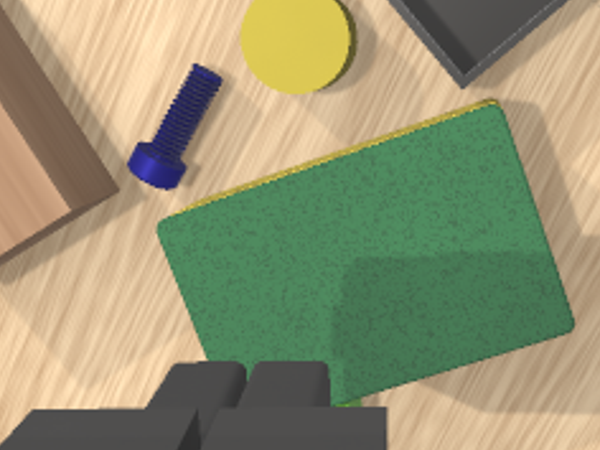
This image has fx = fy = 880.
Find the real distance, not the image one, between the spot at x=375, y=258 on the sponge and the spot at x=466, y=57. ~3 inches.
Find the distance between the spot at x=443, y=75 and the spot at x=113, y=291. ~6 inches.
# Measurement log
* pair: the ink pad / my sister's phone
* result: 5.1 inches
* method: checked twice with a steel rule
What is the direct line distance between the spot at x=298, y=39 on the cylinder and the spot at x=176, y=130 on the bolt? ~2 inches.
